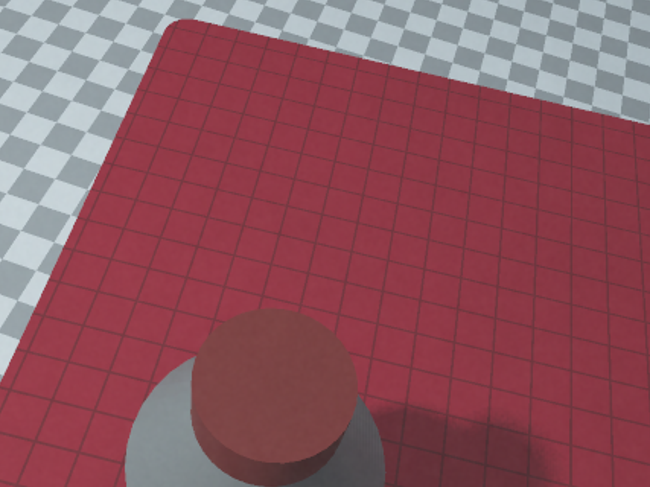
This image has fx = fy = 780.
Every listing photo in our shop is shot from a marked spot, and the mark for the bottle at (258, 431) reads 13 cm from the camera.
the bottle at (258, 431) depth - 13 cm
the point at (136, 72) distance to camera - 35.6 cm
